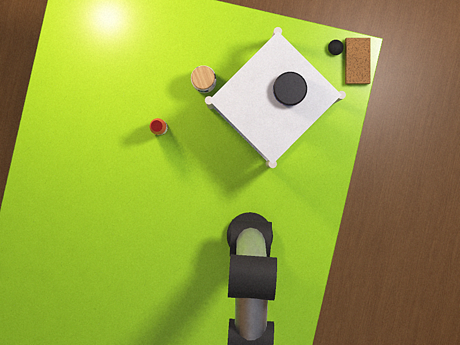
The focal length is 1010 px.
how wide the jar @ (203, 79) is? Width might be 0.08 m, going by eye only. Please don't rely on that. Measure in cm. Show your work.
Distance from the camera: about 266.3 cm
Edges: (191, 79), (215, 79)
Span in the image = 215 - 191 = 24 px
Real span = distance from the camera * span in the image / focal length = 266.3 * 24 / 1010 = 6.3 cm
